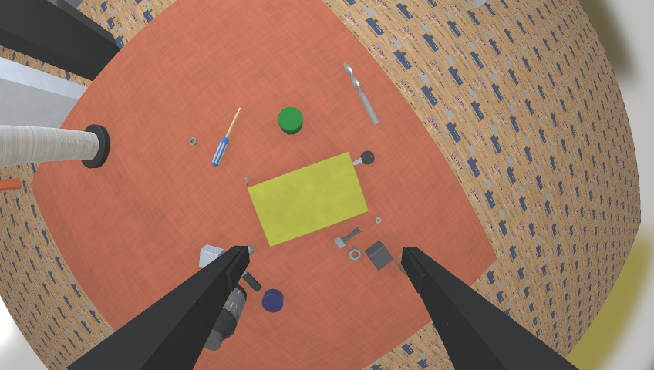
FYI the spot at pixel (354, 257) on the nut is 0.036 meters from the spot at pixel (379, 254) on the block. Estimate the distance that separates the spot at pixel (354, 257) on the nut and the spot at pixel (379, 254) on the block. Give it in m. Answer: 0.036 meters
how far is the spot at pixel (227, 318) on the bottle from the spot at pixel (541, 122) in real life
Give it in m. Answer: 1.804 meters
